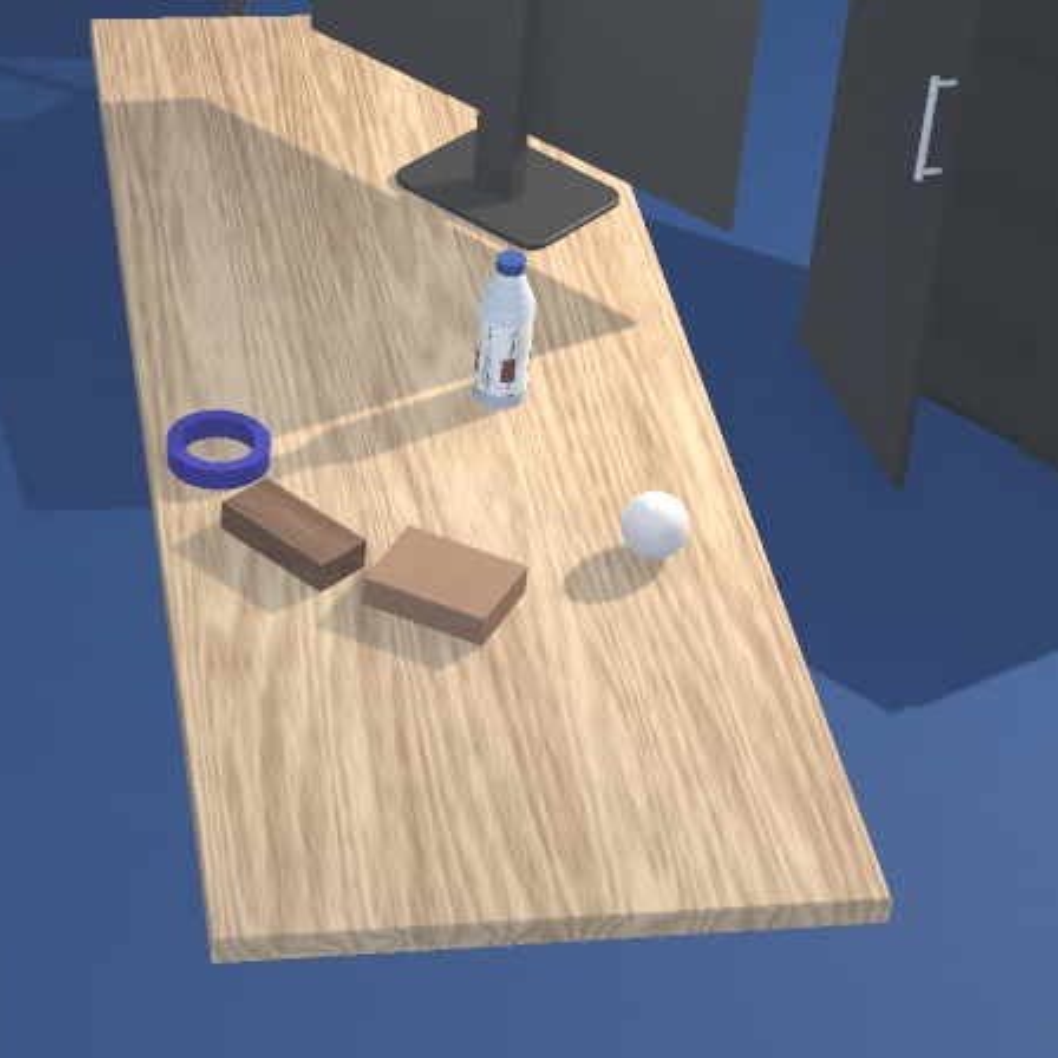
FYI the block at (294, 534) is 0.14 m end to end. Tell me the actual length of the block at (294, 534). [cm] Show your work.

Physical size = 14.0 cm (from the question)
There's nothing to calculate: the length is 14.0 cm.
